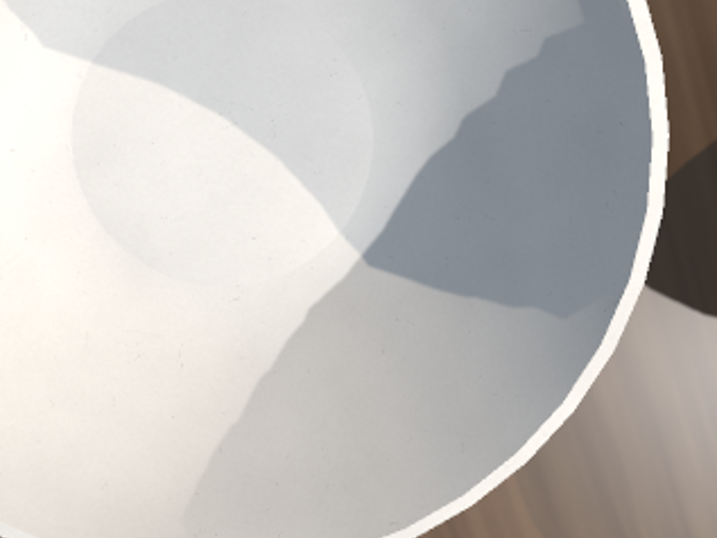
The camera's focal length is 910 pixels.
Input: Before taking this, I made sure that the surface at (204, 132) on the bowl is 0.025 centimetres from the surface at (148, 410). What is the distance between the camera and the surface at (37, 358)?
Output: Approximately 19.7 centimetres.
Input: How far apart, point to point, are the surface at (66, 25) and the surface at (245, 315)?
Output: Approximately 7.7 centimetres.
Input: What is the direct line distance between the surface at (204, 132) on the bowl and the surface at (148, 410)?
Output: That 0.025 centimetres doesn't fit this picture. I'd estimate 6.4 centimetres.
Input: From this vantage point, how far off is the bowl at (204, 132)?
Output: Approximately 20 centimetres.
